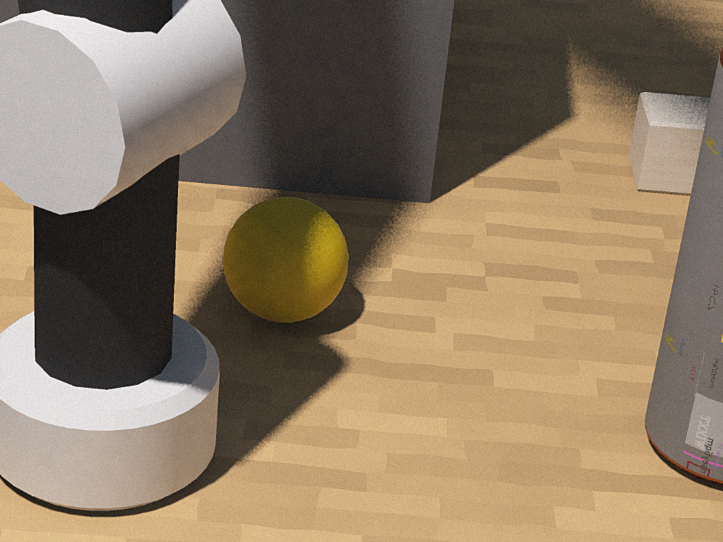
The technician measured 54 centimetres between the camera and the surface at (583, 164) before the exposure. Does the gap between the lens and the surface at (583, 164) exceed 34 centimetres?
yes
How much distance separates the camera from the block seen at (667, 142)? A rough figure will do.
52 centimetres
